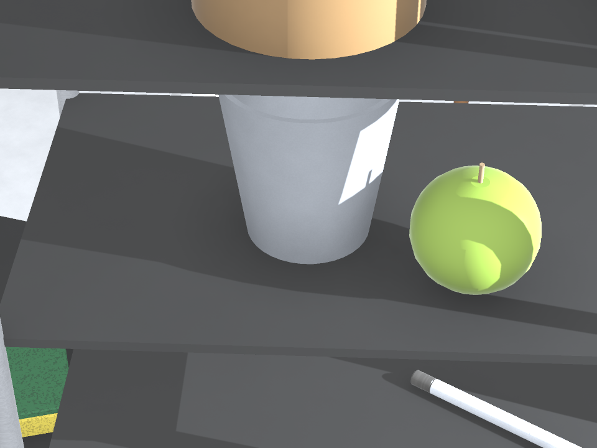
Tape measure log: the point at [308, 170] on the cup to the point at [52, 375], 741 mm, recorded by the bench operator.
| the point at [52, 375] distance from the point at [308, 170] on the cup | 741 mm |
